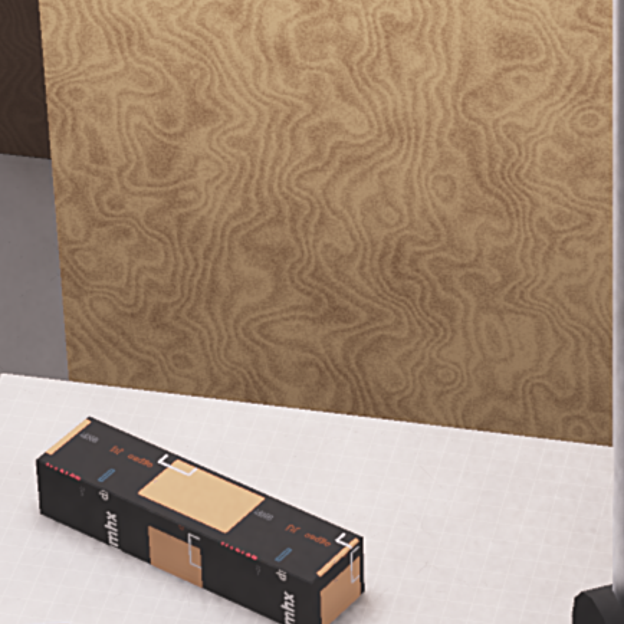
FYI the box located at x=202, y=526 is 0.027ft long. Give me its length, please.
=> It looks closer to 0.6ft, so I'd double-check that 0.027ft.
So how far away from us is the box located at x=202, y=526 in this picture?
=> 7ft
